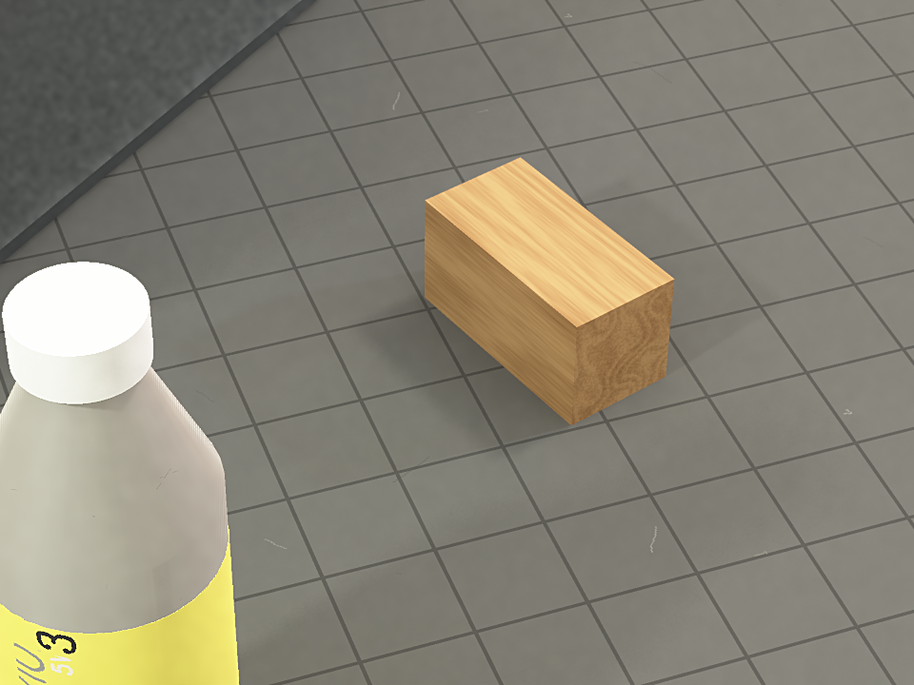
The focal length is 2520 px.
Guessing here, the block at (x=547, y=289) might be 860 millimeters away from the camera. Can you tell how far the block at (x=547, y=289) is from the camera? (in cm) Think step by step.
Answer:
Actual size ≈ 8.6 cm
Endpoints: (440, 193), (655, 381)
Apparent size = √((655 - 440)² + (381 - 193)²) = 286 px
Depth = focal length · actual size / apparent size = 2520 · 8.6 / 286 = 75.8 cm
